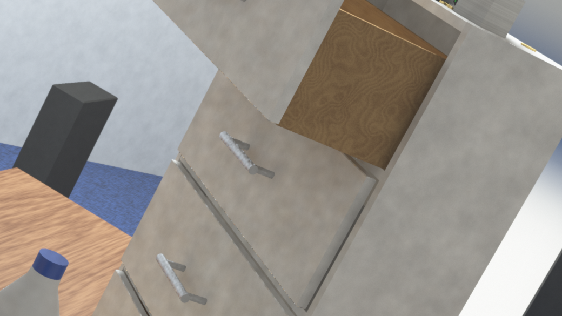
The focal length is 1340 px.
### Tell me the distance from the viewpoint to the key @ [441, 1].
1.4 m.

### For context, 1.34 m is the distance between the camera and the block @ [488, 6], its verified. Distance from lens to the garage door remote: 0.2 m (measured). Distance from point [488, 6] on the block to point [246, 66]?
0.25 m.

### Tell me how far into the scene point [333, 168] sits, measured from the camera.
1.39 m.

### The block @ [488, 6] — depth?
1.34 m.

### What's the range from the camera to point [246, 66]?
1.35 m.

